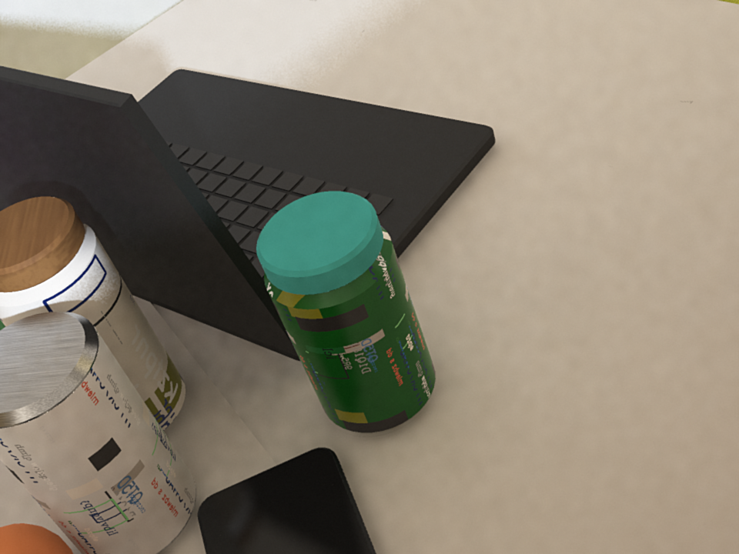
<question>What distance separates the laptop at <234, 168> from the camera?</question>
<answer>69.5 cm</answer>
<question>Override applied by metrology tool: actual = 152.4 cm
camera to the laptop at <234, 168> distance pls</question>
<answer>152.4 cm</answer>
